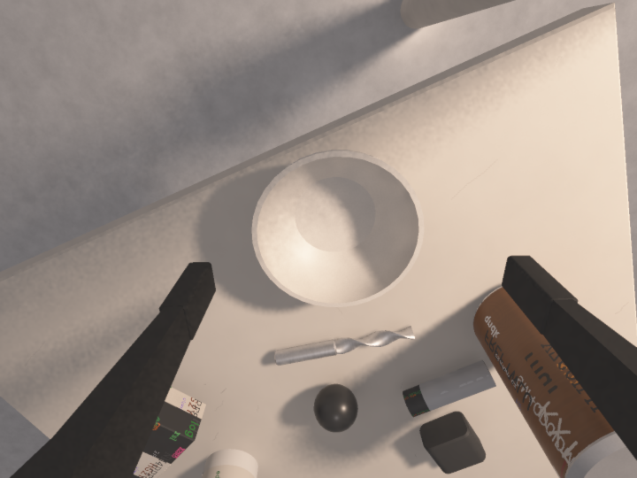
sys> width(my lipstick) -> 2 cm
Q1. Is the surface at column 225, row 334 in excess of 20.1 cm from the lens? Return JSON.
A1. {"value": true}

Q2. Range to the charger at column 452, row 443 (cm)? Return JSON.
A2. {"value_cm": 30.4}

